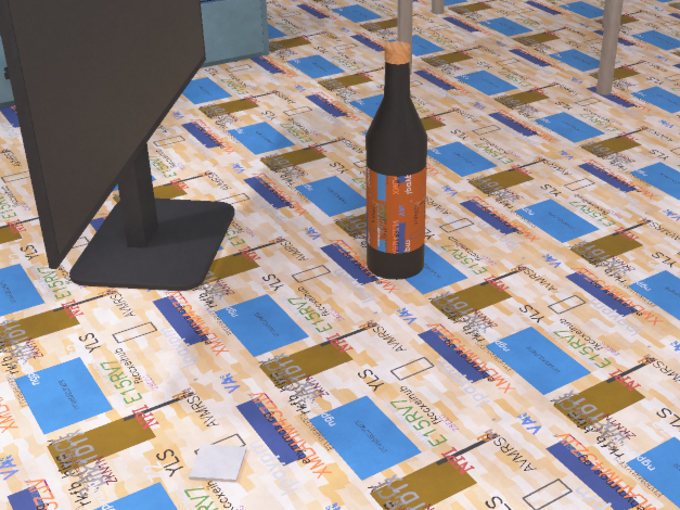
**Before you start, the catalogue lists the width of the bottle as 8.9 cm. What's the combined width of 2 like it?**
It works out to 17.8 cm.

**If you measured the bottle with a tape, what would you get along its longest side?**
The overall length of the bottle works out to 36.8 cm.

